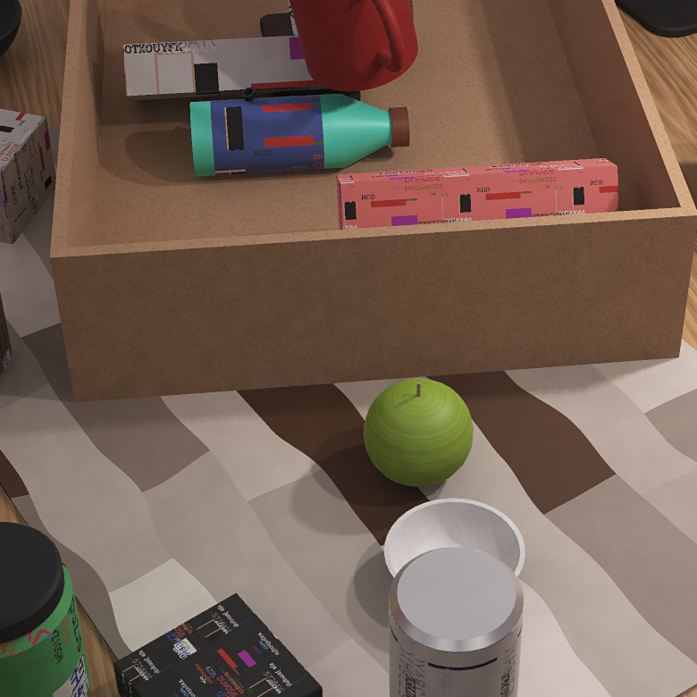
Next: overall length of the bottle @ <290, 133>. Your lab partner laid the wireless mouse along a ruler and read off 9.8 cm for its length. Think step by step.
Depth: about 127.3 cm
Endpoints: (192, 139), (408, 126)
Span in the image = sqrt((408 - 192)^2 + (139 - 126)^2) = 216 px
Focal length: about 1720 px
True span = depth * span in the image / focal length = 127.3 * 216 / 1720 = 16.0 cm
